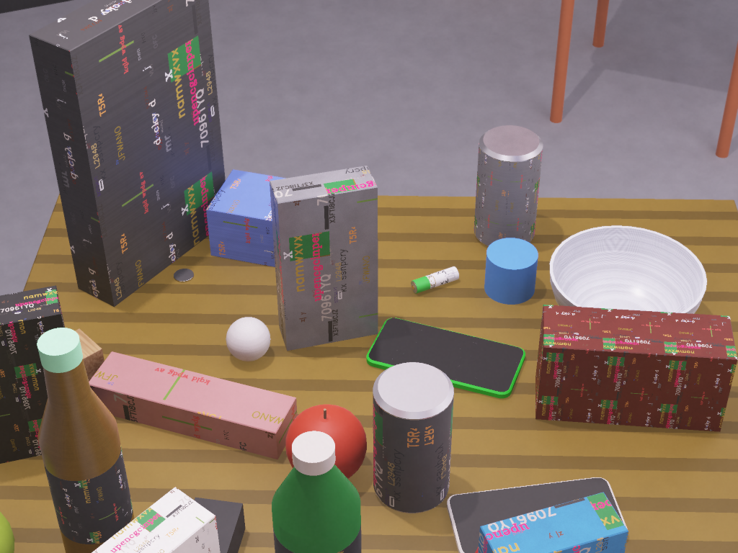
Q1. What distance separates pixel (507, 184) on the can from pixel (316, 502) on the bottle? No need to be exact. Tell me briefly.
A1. Approximately 21 inches.

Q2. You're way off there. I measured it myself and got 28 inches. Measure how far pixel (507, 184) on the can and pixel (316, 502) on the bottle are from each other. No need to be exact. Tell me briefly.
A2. 28 inches

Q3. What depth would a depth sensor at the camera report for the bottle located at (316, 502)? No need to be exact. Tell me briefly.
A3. The depth is 48 inches.

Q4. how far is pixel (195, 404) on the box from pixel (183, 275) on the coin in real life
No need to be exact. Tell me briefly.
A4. Straight line: 12 inches.

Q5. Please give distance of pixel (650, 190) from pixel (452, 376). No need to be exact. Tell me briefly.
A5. It comes to 87 inches.

